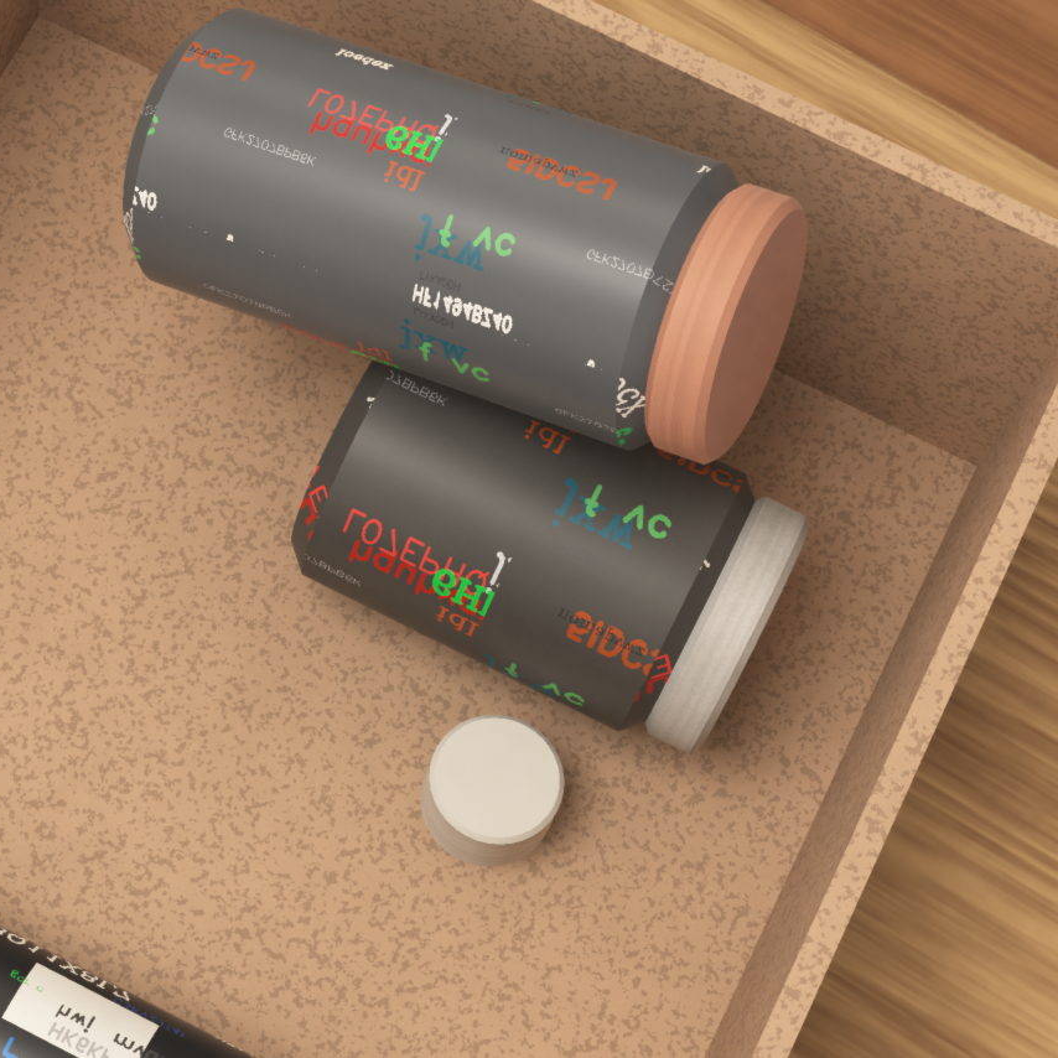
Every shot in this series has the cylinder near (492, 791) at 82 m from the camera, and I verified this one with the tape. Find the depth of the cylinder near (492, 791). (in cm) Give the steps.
82 m can't be right, so I'll go by the picture.
Real size ~ 3.3 cm
Opposite edges: (431, 760), (552, 820)
Apparent size = sqrt((552 - 431)**2 + (820 - 760)**2) = 135 px
Focal length ~ 3310 px
Depth = focal length * real size / apparent size = 3310 * 3.3 / 135 = 80.9 cm
